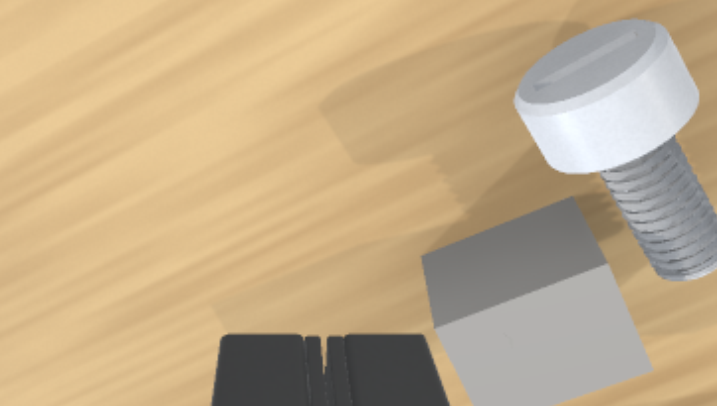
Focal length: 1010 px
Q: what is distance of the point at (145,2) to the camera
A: Approximately 20.3 centimeters.
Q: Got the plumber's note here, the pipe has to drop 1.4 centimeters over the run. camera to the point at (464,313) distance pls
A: Approximately 20.4 centimeters.
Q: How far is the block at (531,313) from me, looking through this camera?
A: Approximately 20.3 centimeters.
